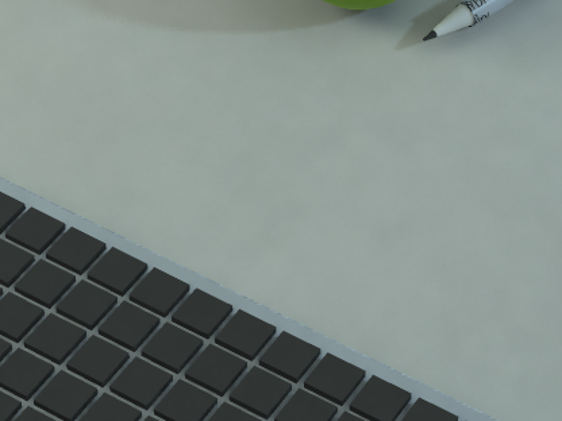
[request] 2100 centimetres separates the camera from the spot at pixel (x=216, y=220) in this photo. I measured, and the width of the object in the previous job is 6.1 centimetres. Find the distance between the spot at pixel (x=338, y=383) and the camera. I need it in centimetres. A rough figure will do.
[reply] 79 centimetres
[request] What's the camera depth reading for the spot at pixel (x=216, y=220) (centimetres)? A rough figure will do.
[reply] I think there's been a mix-up: it looks like 87 centimetres, not 2100 centimetres.
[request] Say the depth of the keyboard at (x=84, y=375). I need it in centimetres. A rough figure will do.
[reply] 80 centimetres
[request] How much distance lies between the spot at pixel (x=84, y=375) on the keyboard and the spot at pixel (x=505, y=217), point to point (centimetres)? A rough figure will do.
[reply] 18 centimetres
